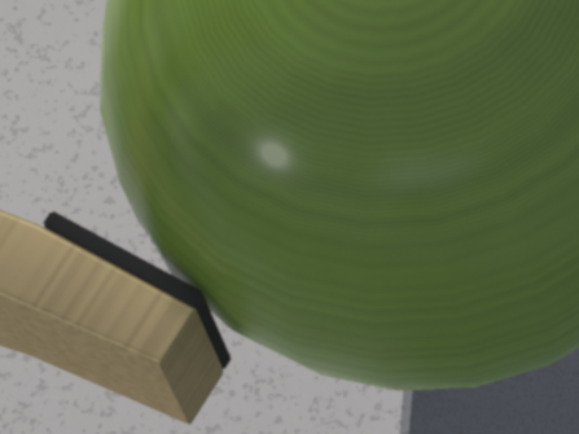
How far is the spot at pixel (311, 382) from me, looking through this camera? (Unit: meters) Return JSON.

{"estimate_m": 0.721}

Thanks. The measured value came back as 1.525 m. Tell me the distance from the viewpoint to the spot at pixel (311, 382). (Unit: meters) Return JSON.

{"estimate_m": 1.525}

